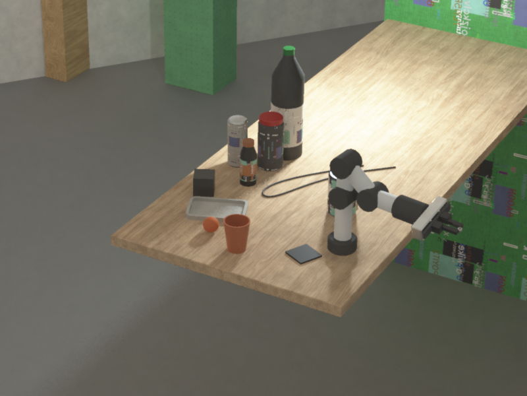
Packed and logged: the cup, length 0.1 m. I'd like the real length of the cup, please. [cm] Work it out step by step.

Actual span ≈ 10.0 cm (from the question)
There's nothing to calculate: the length is 10.0 cm.
